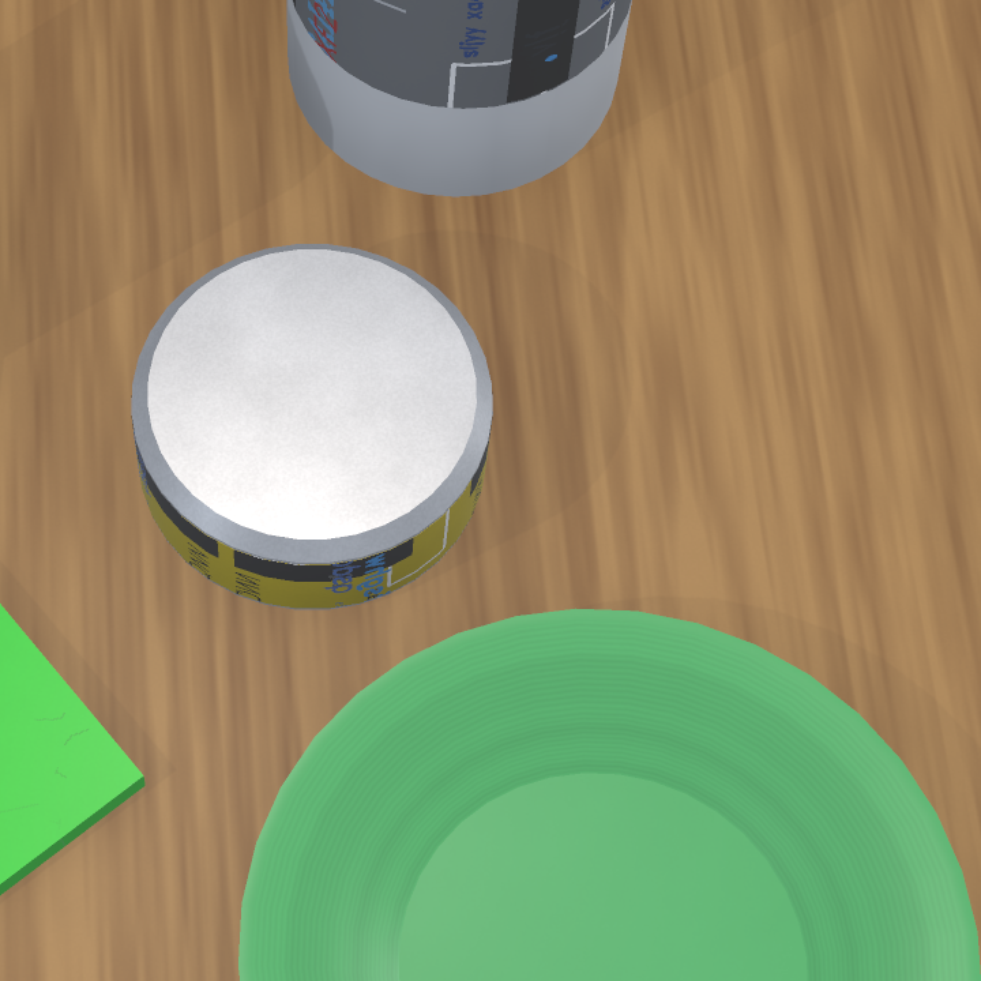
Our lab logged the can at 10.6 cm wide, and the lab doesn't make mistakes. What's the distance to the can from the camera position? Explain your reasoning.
Real size = 10.6 cm (from the question)
Edges: (134, 427), (491, 427)
Apparent size = 491 − 134 = 357 px
Focal length ≈ 2620 px
Distance = focal length × real size / apparent size = 2620 × 10.6 / 357 = 77.8 cm
